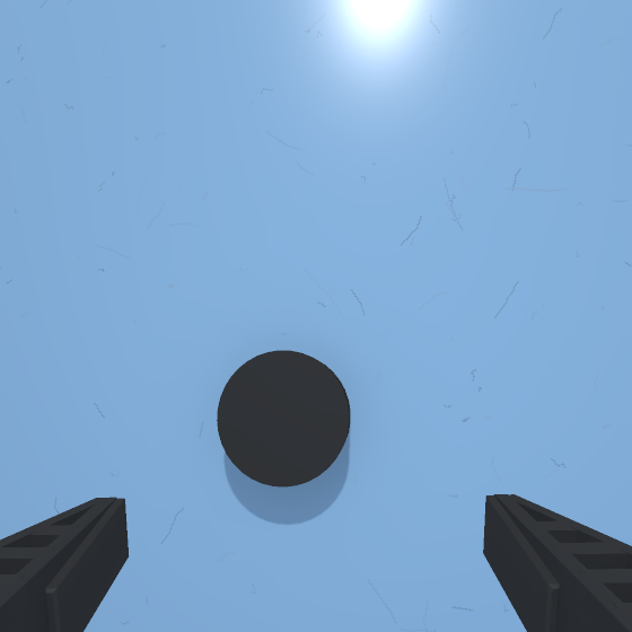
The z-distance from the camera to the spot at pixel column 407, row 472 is 16.7 cm.
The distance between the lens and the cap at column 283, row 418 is 16.1 cm.
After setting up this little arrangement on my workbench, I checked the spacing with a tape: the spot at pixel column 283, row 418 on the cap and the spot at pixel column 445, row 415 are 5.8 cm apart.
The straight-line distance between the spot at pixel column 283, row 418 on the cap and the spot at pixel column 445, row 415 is 5.8 cm.
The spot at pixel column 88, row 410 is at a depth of 18.5 cm.
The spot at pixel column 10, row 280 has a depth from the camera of 19.7 cm.
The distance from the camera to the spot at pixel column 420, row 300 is 17.7 cm.
